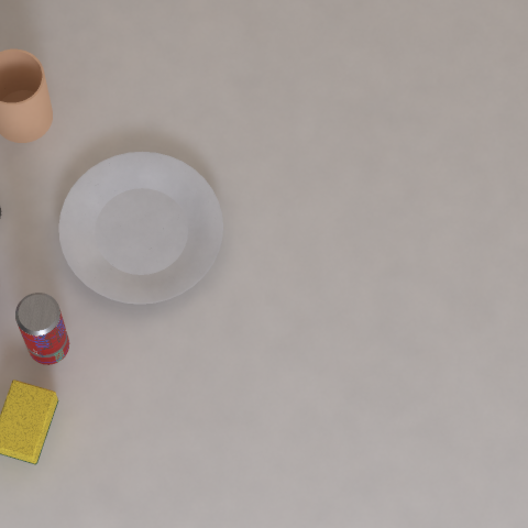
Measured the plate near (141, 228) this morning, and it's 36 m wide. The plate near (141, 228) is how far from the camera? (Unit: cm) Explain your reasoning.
36 m can't be right, so I'll go by the picture.
Real span ~ 21.1 cm
Edge pixels: (84, 284), (196, 172)
Span in pixels = sqrt((196 - 84)**2 + (284 - 172)**2) = 158 px
Focal length ~ 1320 px
Depth = focal length * real span / span in pixels = 1320 * 21.1 / 158 = 176.3 cm
